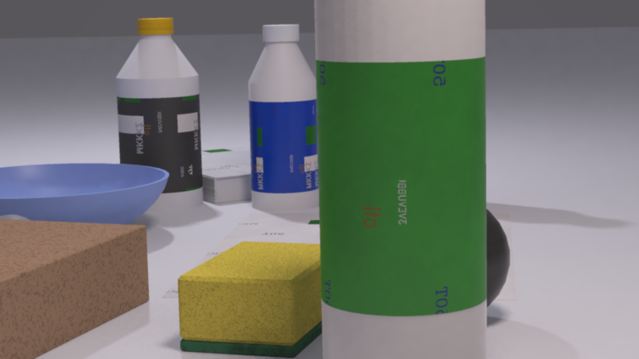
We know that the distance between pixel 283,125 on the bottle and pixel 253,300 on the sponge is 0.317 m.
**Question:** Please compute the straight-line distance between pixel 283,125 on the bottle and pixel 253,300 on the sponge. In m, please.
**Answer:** 0.317 m.

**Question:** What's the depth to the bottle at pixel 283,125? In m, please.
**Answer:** Roughly 0.787 m.

